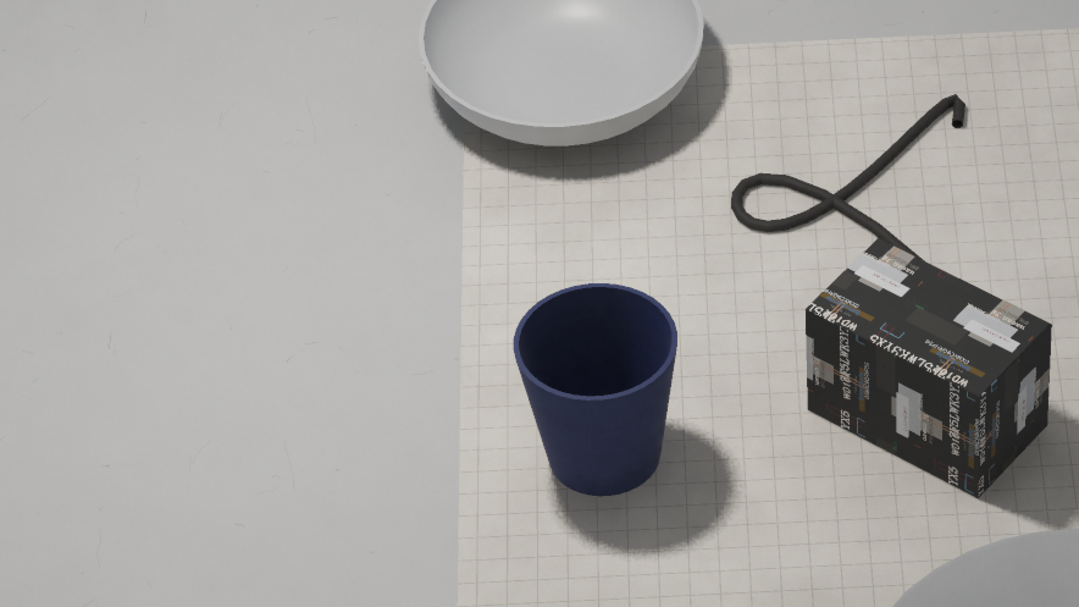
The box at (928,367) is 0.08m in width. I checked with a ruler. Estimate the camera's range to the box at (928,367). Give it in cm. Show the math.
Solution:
Actual size ~ 8.0 cm (as stated)
Edge pixels: (885, 449), (967, 284)
Size in the image = sqrt((967 - 885)**2 + (449 - 284)**2) = 184 px
Focal length ~ 3850 px
Distance = focal length * actual size / size in the image = 3850 * 8.0 / 184 = 167.4 cm
